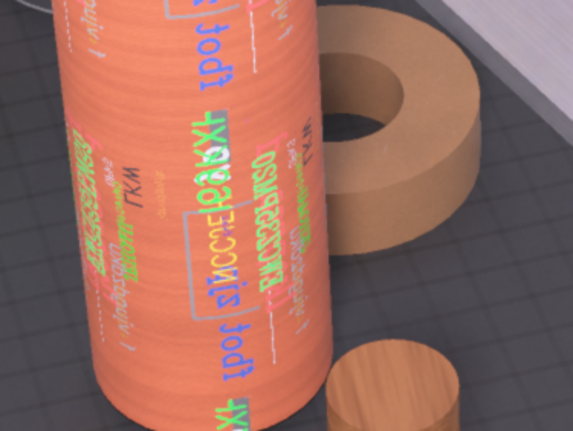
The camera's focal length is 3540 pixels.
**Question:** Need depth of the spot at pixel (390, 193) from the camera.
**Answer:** about 31.6 inches

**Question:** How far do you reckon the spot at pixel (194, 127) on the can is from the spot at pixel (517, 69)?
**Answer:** about 6.3 inches

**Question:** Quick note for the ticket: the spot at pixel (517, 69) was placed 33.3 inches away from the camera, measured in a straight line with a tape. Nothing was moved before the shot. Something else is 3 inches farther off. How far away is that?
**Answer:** 36.3 inches

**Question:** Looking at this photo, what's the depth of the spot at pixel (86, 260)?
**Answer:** about 29.6 inches

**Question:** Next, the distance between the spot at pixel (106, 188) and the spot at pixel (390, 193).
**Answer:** about 3.9 inches

